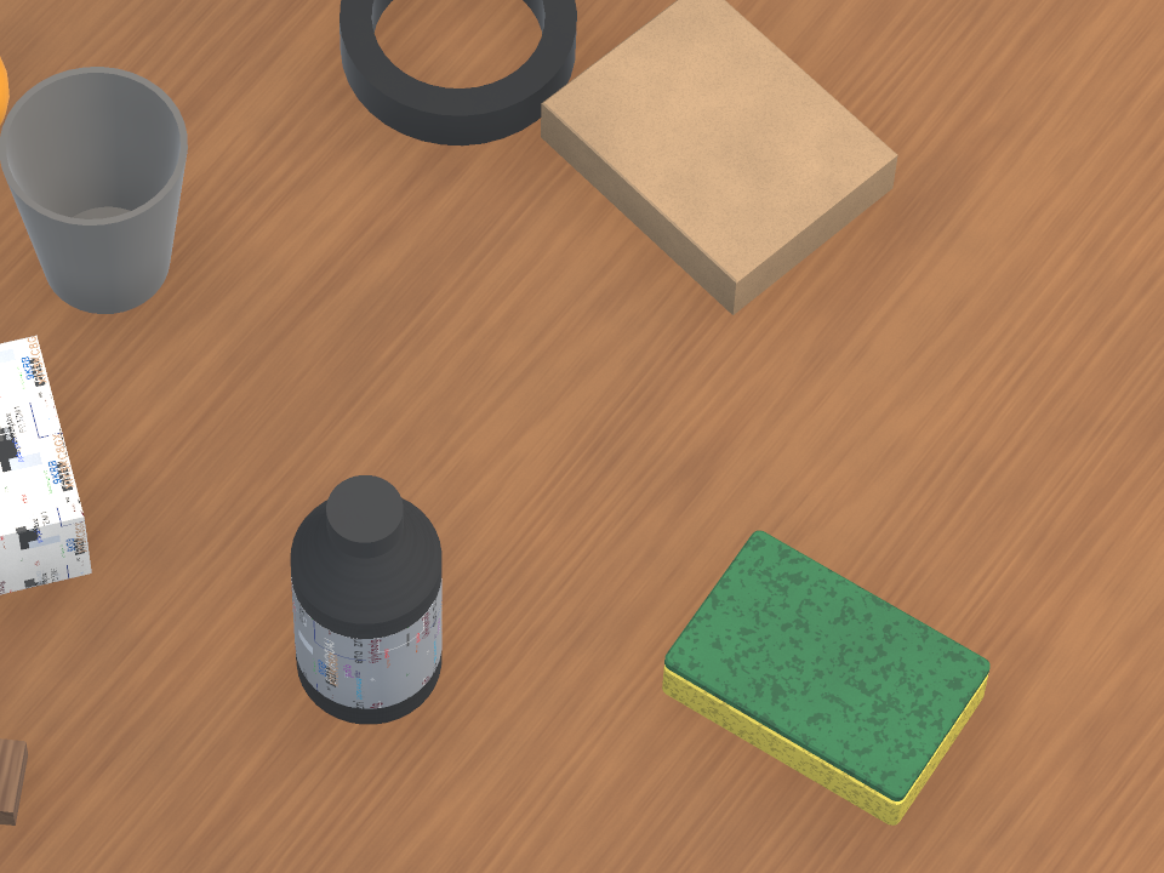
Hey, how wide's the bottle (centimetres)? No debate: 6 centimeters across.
6 centimeters
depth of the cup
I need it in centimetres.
211 centimeters
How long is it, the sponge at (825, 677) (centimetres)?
12 centimeters
